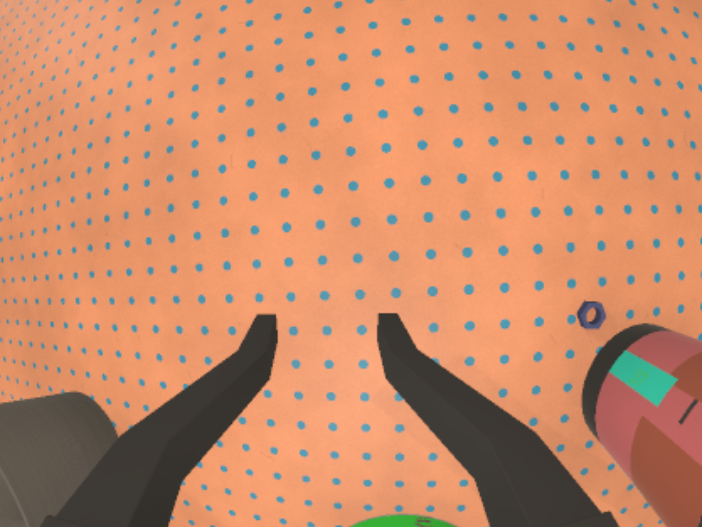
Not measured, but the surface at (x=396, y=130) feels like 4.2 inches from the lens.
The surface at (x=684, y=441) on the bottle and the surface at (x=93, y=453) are 8.9 inches apart.
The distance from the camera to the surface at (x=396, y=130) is 5.6 inches.
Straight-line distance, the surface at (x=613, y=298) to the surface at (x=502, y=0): 4.9 inches.
